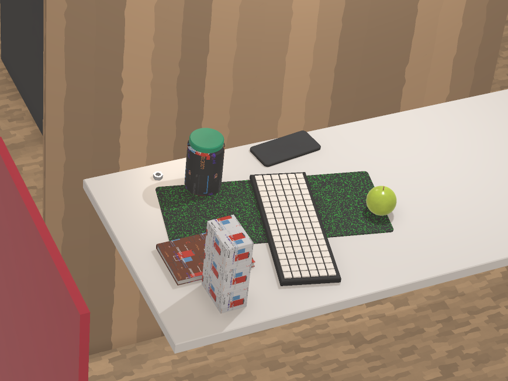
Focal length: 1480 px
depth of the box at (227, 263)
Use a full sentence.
The box at (227, 263) has a depth from the camera of 9.6 feet.
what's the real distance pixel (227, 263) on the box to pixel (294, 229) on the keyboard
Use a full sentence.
A straight line from pixel (227, 263) on the box to pixel (294, 229) on the keyboard would be 1.1 feet long.
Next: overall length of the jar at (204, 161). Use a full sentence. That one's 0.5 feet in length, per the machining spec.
The span of the jar at (204, 161) along its longest direction is 0.5 feet.
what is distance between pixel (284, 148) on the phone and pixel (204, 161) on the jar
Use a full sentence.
The segment joining pixel (284, 148) on the phone and pixel (204, 161) on the jar has a length of 0.9 feet.
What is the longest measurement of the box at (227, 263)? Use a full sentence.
The longest visible dimension of the box at (227, 263) is 0.7 feet.
